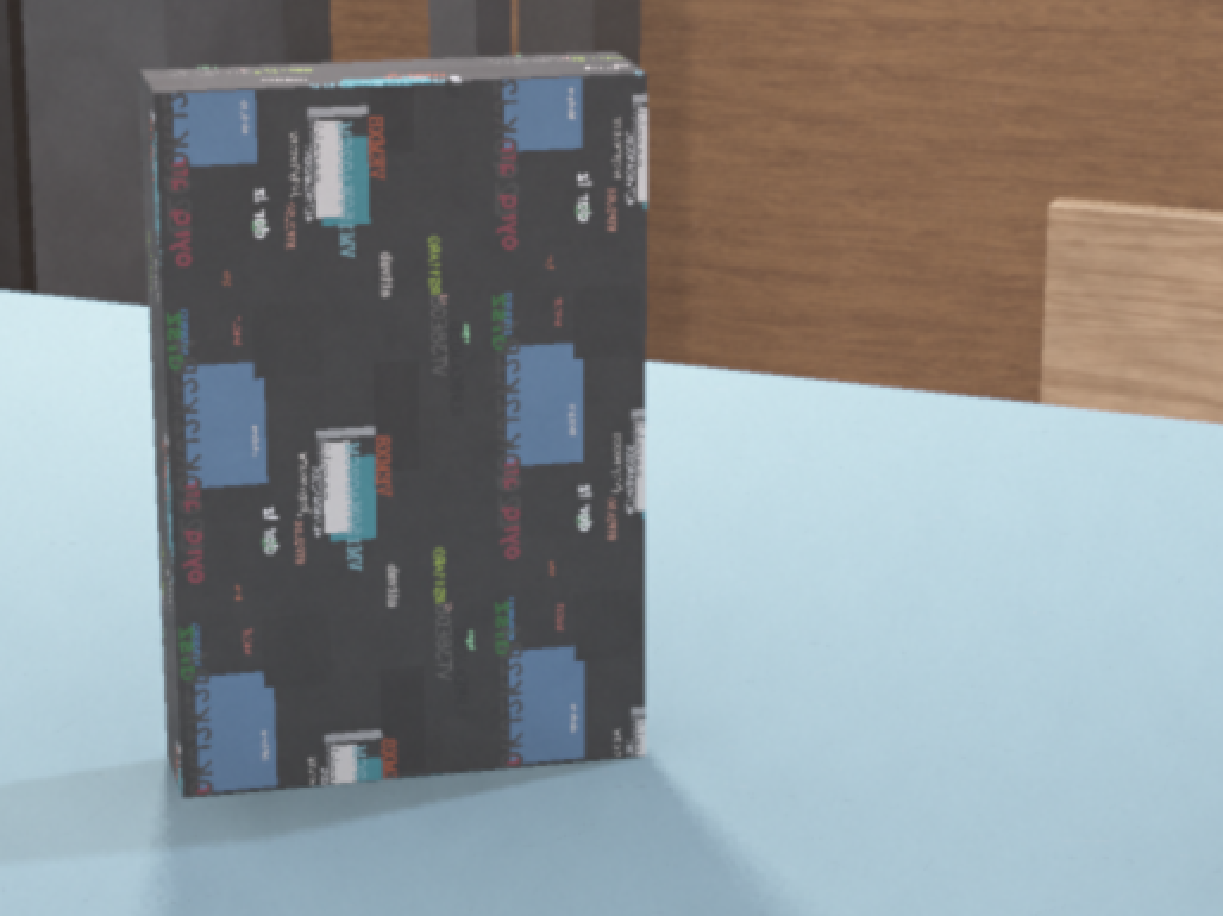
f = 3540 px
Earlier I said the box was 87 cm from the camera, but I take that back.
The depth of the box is 146 cm.
